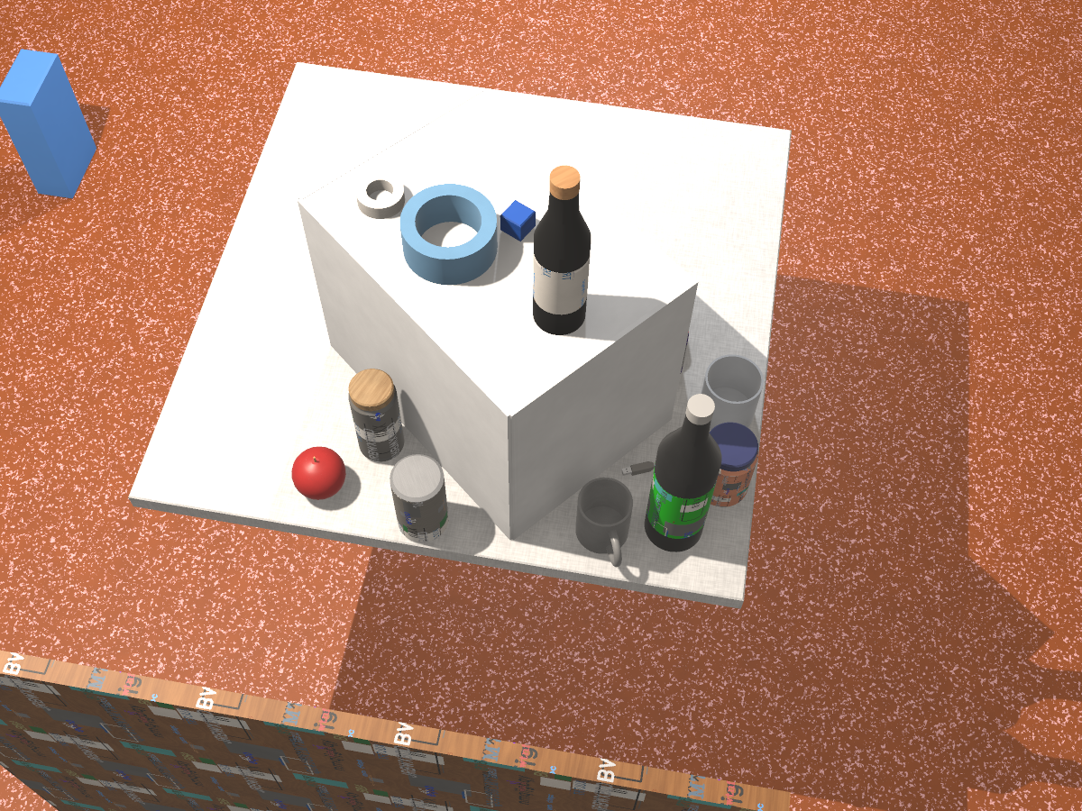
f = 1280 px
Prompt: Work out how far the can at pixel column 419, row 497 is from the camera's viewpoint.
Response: About 154 centimetres.

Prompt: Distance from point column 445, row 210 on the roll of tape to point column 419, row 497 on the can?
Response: About 34 centimetres.

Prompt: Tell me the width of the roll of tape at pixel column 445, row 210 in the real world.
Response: About 11 centimetres.

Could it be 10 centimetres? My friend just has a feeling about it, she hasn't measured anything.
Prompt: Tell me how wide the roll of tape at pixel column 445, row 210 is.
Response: About 11 centimetres.

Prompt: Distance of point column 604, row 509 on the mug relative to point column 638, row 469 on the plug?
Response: About 7 centimetres.

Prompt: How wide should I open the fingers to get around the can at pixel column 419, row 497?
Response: About 6 centimetres.

